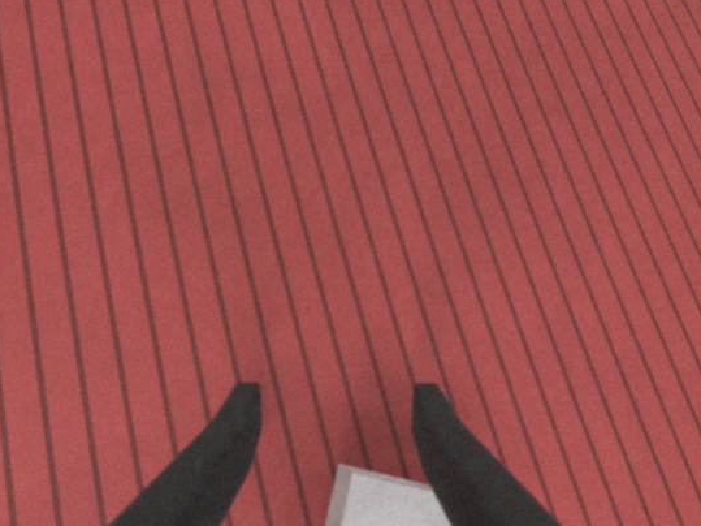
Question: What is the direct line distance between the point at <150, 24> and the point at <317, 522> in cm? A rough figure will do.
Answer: 18cm

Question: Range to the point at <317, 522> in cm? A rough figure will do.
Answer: 14cm

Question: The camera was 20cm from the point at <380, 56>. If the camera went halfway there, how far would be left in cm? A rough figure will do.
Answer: 10cm

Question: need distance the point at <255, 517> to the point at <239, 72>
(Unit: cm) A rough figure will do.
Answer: 15cm

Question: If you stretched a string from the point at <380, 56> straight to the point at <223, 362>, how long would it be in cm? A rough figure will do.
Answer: 14cm

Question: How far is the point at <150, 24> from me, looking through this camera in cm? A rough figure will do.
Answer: 18cm

